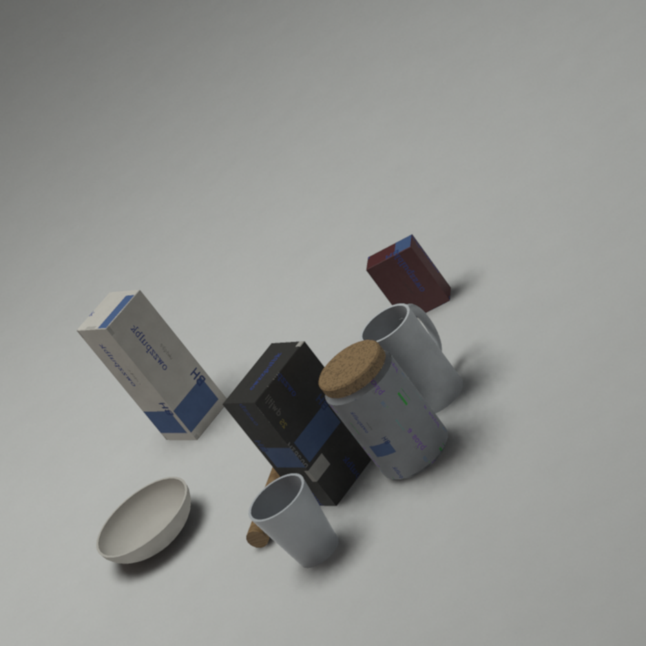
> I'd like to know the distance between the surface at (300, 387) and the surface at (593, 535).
roughly 0.44 metres
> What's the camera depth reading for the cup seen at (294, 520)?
Depth: 2.47 metres.
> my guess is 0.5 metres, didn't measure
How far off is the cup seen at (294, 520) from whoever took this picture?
About 2.47 metres from the camera.
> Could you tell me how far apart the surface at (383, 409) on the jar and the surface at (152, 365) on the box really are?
Close to 0.48 metres.
